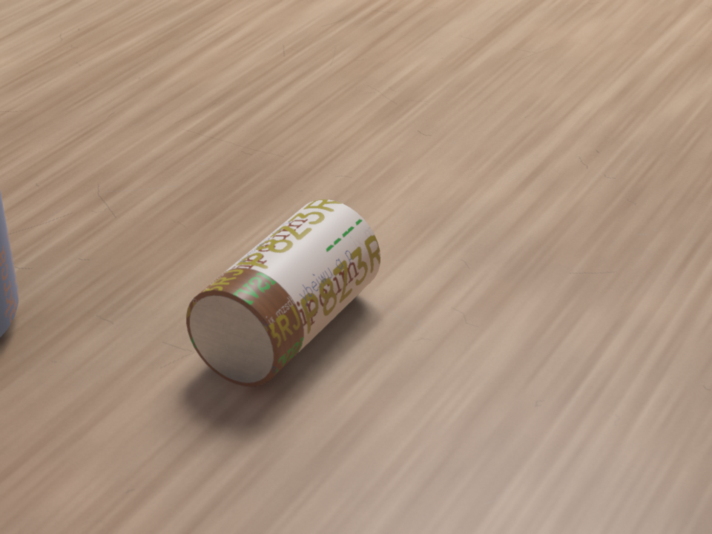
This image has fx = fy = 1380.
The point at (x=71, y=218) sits 50cm from the camera.
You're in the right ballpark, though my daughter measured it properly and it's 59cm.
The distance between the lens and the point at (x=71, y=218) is 59cm.
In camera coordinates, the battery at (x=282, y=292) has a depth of 48cm.
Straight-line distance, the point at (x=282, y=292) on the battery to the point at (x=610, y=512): 13cm.
